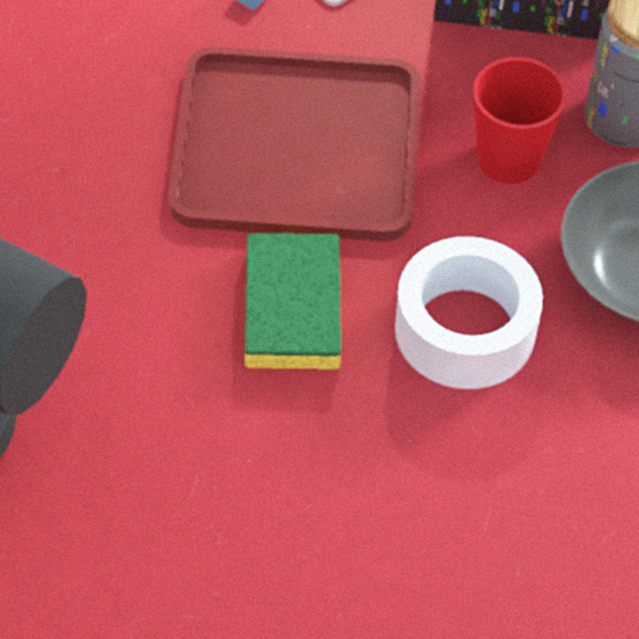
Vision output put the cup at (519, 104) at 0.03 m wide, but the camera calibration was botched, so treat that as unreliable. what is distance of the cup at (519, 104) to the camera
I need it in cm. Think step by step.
Physical size ≈ 6.5 cm
Edge pixels: (475, 120), (558, 120)
Size in pixels = 558 − 475 = 83 px
Focal length ≈ 2150 px
Distance = focal length × physical size / size in pixels = 2150 × 6.5 / 83 = 168.4 cm
